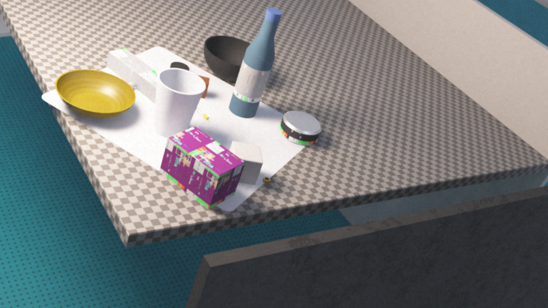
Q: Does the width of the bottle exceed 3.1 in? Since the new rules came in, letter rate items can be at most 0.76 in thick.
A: No
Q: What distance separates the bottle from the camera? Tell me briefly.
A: Depth: 50.8 in.
